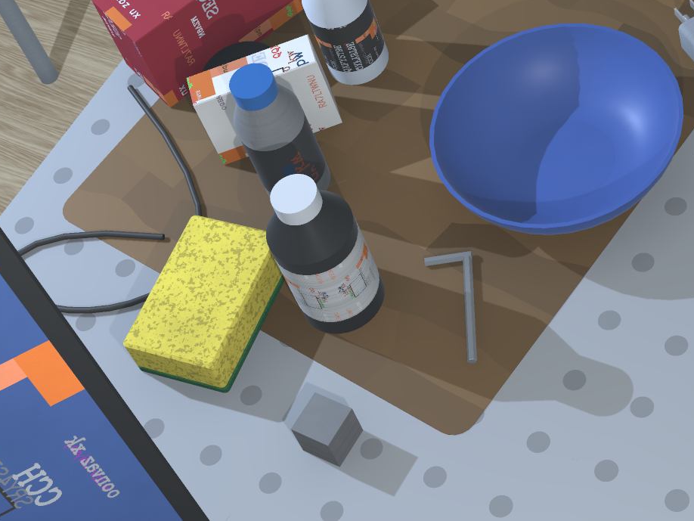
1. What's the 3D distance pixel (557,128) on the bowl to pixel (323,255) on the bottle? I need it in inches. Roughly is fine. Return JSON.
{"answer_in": 8}
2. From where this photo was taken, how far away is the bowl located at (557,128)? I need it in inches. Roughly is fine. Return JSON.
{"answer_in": 50}
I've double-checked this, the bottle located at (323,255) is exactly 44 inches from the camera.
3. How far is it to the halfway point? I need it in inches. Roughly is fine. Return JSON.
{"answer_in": 22}
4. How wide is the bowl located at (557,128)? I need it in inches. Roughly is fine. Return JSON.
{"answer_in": 6}
